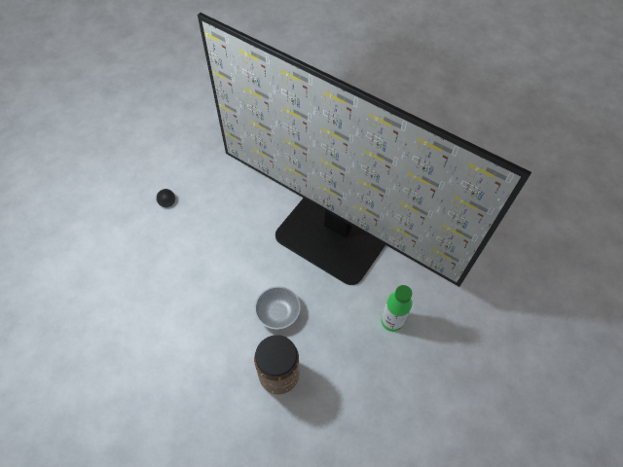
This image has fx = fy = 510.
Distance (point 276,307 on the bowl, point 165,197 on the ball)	35.7 cm.
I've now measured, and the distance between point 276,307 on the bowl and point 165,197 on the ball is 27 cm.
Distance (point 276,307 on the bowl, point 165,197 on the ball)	27 cm.
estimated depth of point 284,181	81.7 cm.
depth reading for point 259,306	78.6 cm.
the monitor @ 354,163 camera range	67.2 cm.
